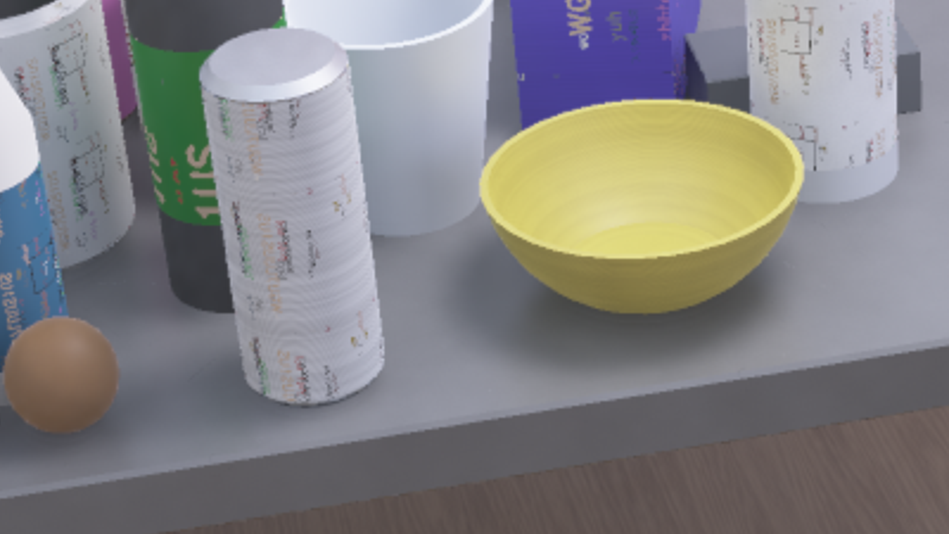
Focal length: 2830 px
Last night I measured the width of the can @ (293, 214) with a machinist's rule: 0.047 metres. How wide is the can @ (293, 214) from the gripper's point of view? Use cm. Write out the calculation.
True size ≈ 4.7 cm (your figure)
There's nothing to calculate: the width is 4.7 cm.
